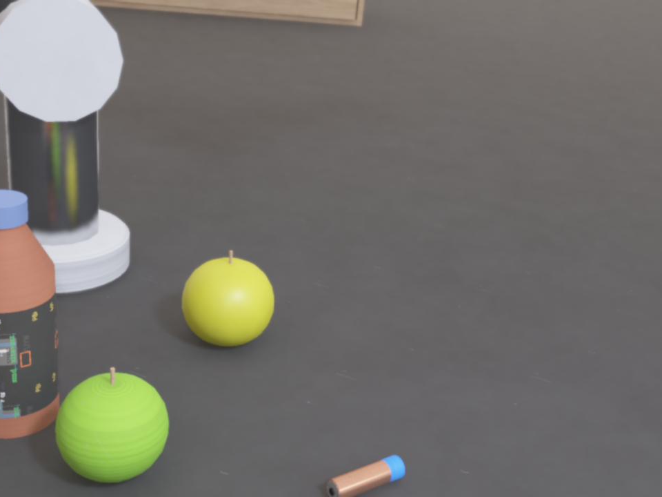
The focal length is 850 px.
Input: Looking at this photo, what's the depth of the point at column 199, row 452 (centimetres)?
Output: 53.7 cm
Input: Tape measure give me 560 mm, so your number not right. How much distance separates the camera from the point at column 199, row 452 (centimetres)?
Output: 56 cm
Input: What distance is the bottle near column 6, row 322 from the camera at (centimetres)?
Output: 52 cm
